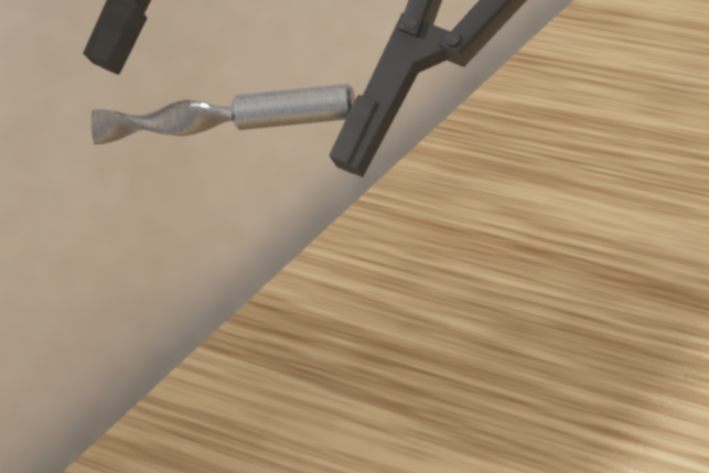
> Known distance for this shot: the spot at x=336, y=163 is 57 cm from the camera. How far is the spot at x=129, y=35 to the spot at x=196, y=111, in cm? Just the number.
3.8
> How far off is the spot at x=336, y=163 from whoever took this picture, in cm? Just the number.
57
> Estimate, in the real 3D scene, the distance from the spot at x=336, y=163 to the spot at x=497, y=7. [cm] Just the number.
7.2
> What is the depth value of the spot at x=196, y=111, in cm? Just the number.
57.8
